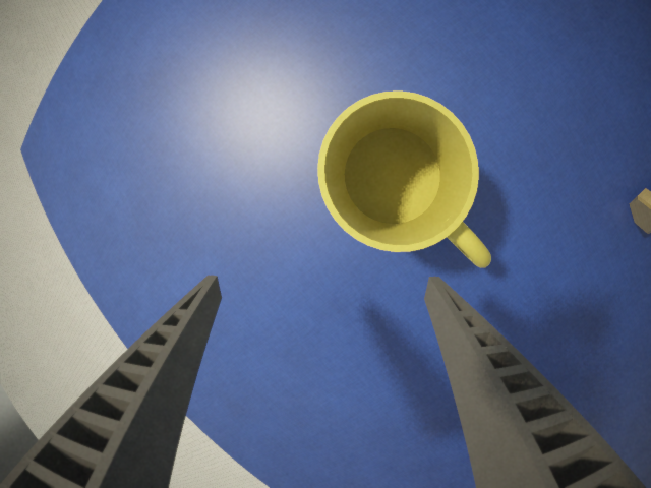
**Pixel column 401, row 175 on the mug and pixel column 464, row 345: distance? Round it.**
Roughly 0.14 m

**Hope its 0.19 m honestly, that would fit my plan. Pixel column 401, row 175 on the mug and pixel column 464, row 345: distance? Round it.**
Roughly 0.14 m

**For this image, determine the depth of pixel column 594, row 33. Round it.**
Roughly 0.14 m

